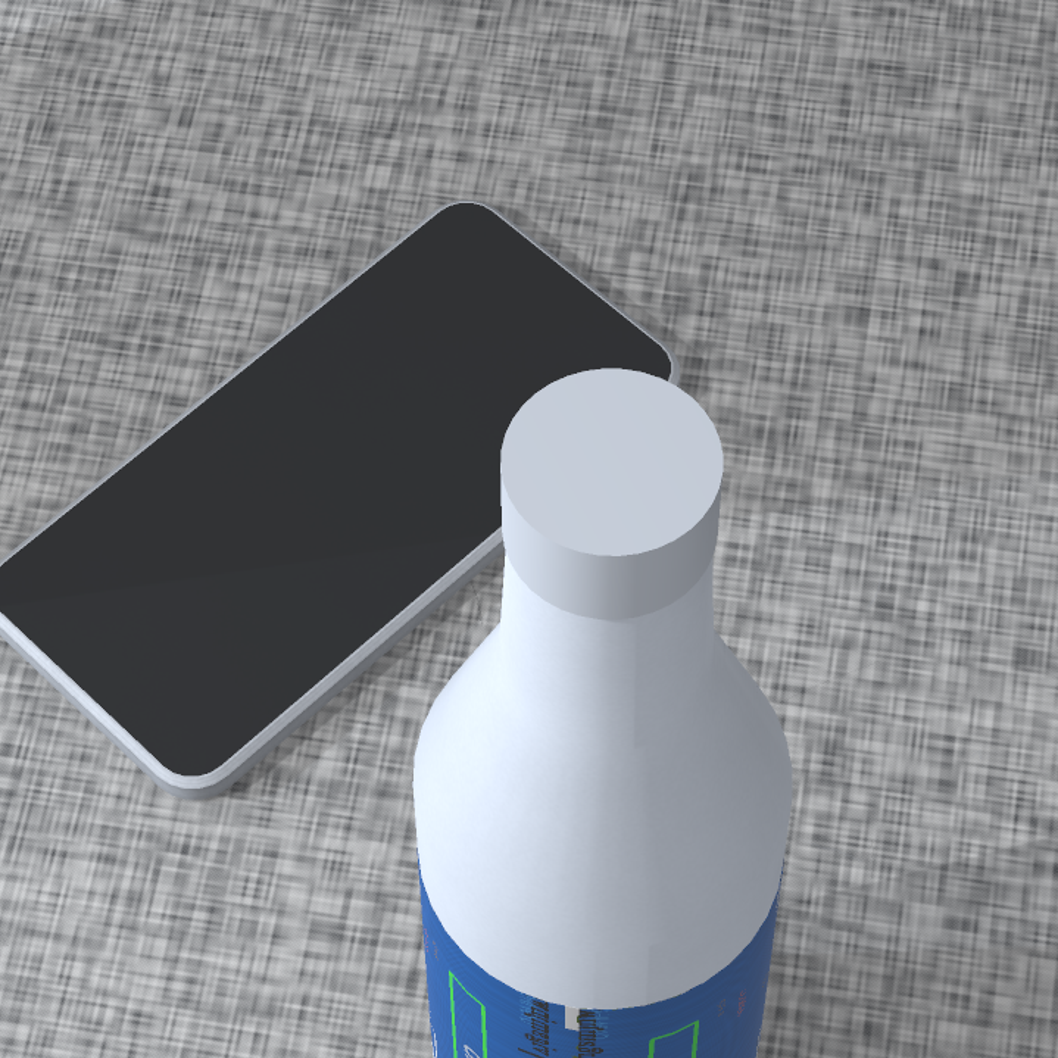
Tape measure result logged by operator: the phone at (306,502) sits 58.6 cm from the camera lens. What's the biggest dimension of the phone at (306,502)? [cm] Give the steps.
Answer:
Depth = 58.6 cm (your figure)
Edges: (76, 706), (578, 275)
Size in the image = sqrt((578 - 76)^2 + (706 - 275)^2) = 662 px
Focal length ≈ 3410 px
Physical size = depth * size in the image / focal length = 58.6 * 662 / 3410 = 11.4 cm
